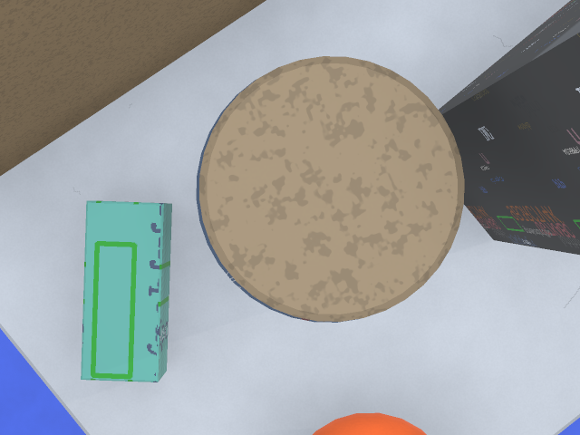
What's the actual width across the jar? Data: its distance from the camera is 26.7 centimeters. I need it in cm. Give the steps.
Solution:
Depth = 26.7 cm (as stated)
Endpoints: (203, 231), (456, 147)
Apparent size = √((456 − 203)² + (231 − 147)²) = 267 px
Focal length ≈ 830 px
Actual size = depth × apparent size ÷ focal length = 26.7 × 267 ÷ 830 = 8.6 cm
